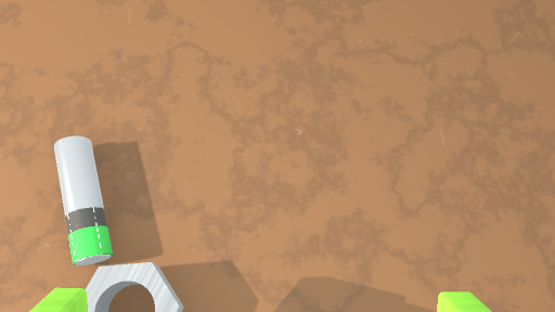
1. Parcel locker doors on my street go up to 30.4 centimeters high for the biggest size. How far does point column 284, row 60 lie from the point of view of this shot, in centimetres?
About 19.8 centimeters
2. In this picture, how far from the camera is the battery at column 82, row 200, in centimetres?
About 14.7 centimeters
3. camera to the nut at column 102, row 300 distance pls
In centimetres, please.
About 13.7 centimeters
